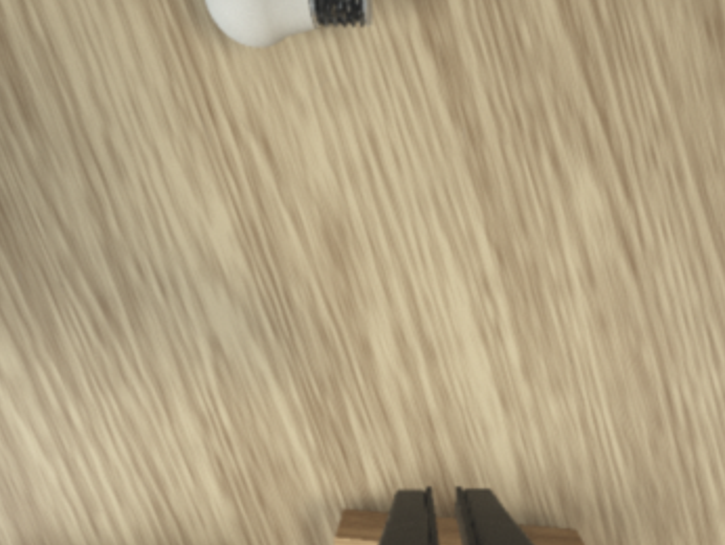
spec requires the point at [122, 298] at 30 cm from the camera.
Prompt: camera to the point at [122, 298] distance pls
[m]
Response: 0.19

